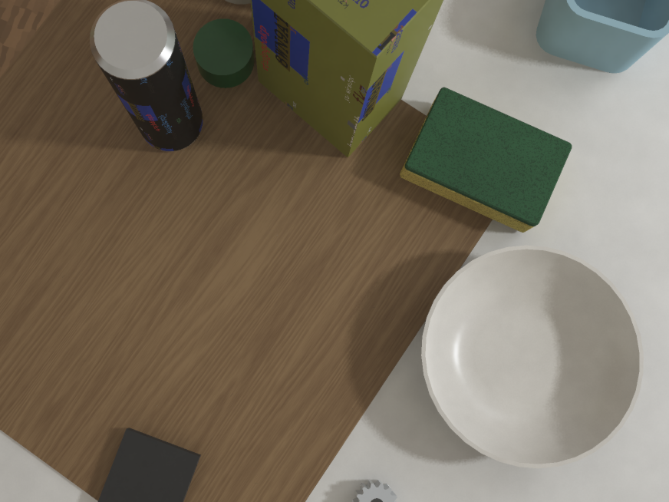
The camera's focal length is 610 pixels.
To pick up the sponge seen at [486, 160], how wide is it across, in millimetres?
About 77 millimetres
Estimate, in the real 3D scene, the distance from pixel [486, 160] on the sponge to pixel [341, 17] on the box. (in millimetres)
About 187 millimetres
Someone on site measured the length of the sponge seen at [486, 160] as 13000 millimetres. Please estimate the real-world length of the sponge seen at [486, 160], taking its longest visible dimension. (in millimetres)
That 13000 millimetres doesn't fit this picture. I'd estimate 112 millimetres.
